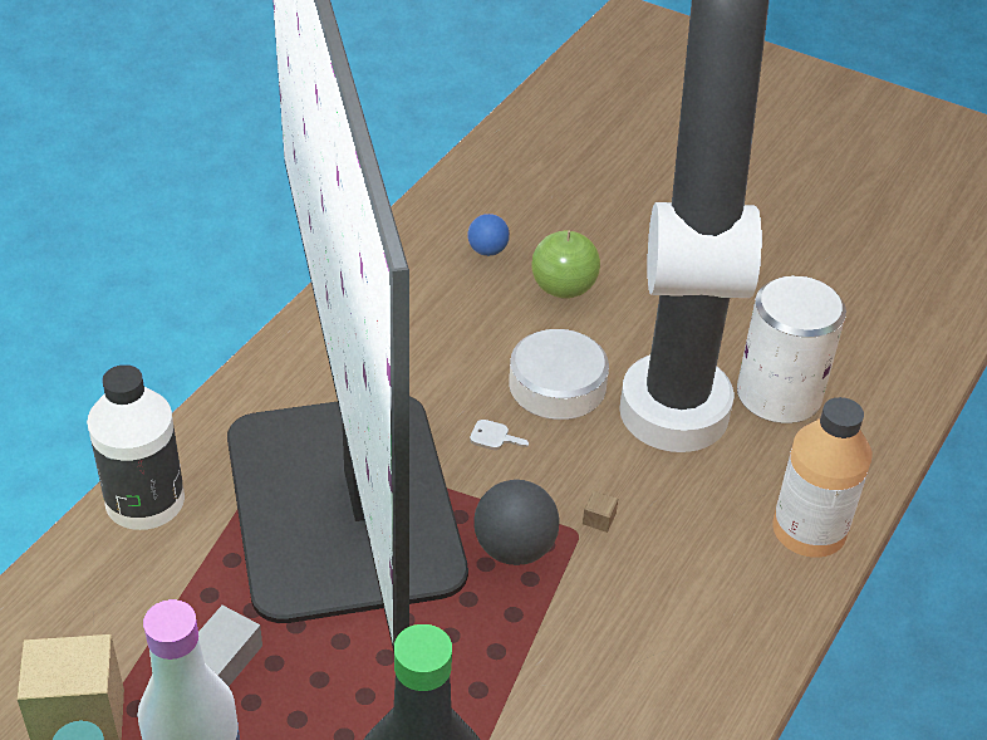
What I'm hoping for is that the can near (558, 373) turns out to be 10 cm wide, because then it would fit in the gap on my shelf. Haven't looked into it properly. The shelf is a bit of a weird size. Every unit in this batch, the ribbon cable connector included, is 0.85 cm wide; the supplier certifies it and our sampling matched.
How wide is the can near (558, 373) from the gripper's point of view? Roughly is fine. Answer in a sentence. The true width of the can near (558, 373) is 8 cm.
